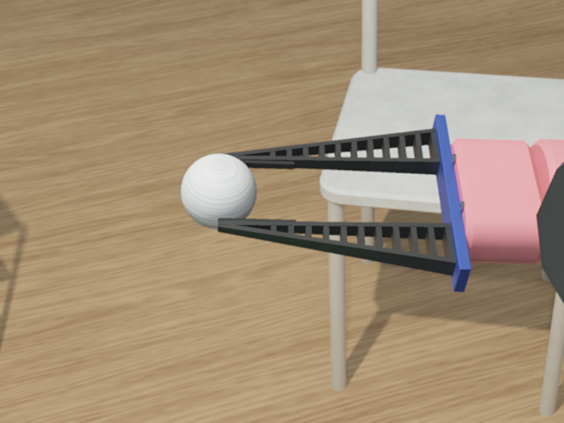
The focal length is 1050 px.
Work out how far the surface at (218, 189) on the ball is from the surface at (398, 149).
Roughly 112 millimeters

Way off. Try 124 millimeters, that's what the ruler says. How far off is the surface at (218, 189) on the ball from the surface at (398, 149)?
124 millimeters

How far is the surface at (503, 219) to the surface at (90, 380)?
Roughly 1763 millimeters

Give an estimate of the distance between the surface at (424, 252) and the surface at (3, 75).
Roughly 1560 millimeters

